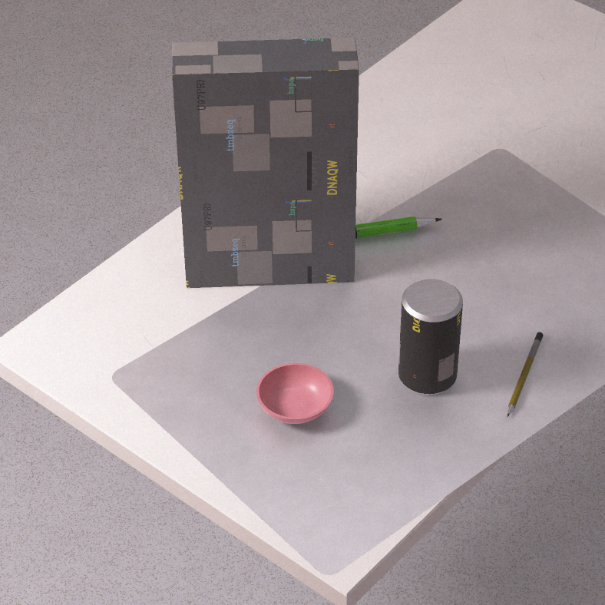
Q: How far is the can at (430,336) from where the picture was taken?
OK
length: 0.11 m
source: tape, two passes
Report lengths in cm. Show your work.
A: True size = 11.0 cm (given)
Endpoints: (427, 394), (433, 279)
Size in the image = √((433 − 427)² + (394 − 279)²) = 115 px
Focal length ≈ 1800 px
Distance = focal length × true size ÷ size in the image = 1800 × 11.0 ÷ 115 = 172.2 cm
